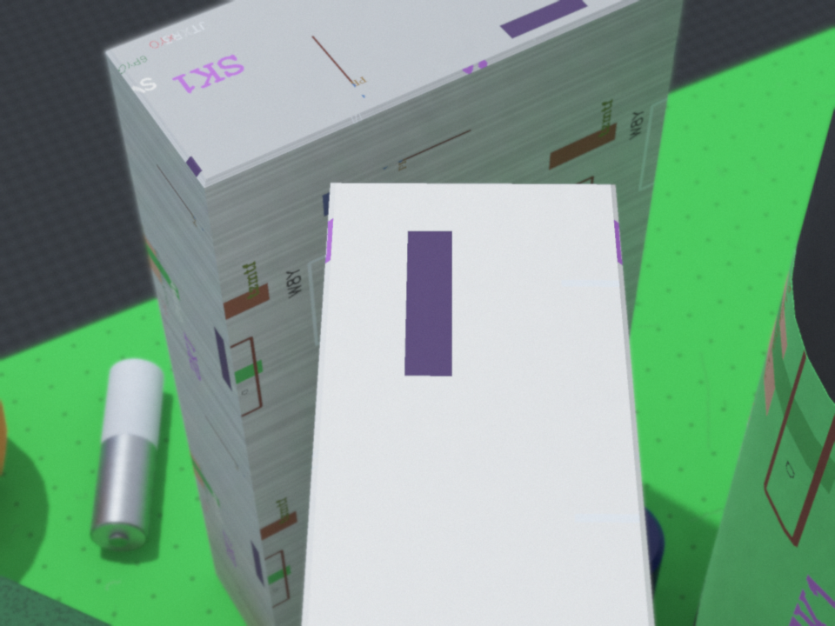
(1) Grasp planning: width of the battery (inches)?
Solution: 0.5
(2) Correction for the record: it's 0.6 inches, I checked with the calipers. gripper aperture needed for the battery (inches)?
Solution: 0.6
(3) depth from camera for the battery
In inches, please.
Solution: 17.2
